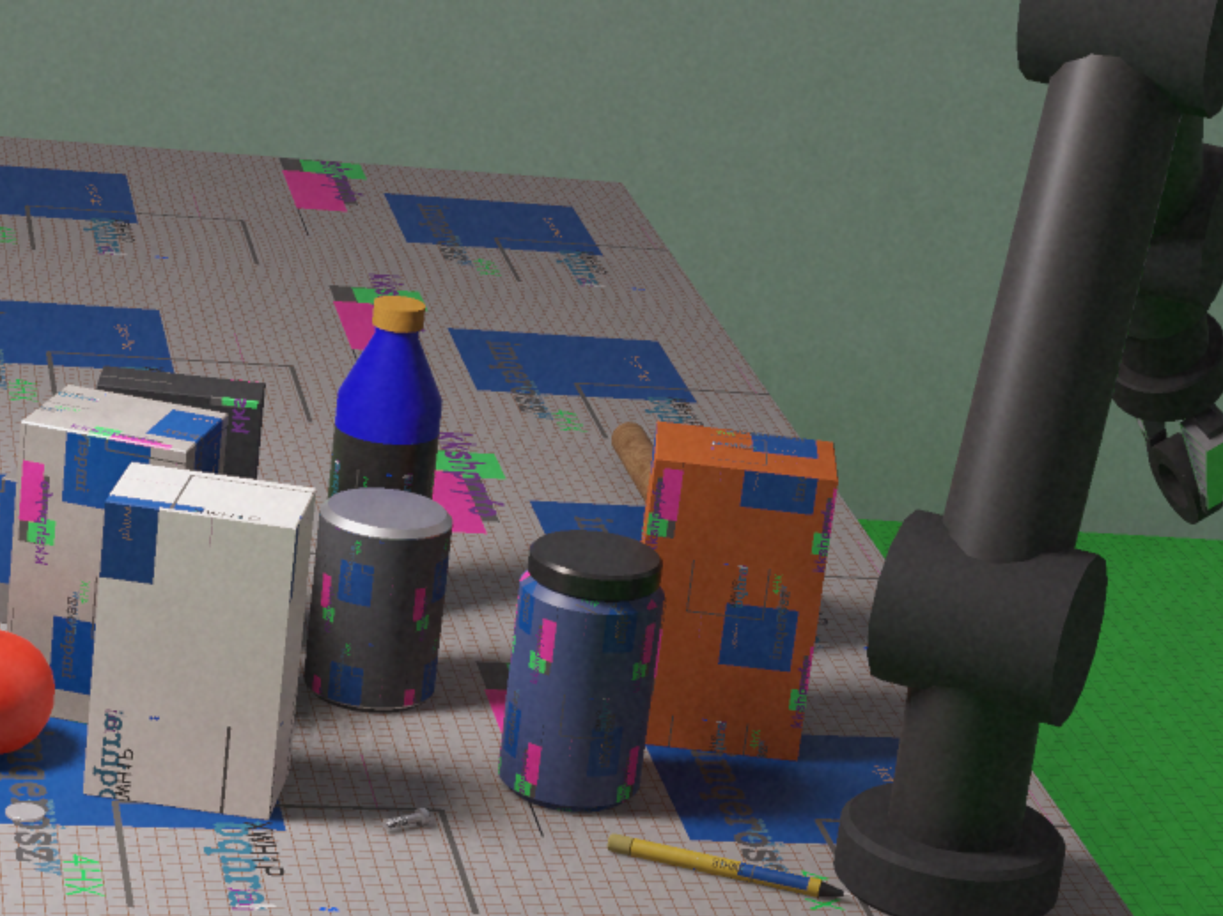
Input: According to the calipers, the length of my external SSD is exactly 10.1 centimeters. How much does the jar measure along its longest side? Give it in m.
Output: 0.15 m or so.
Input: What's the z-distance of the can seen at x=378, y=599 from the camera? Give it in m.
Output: I'd say 2.03 m.
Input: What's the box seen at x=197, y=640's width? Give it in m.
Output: Around 0.1 m across.
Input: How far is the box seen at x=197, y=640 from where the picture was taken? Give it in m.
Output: That's 1.87 m.
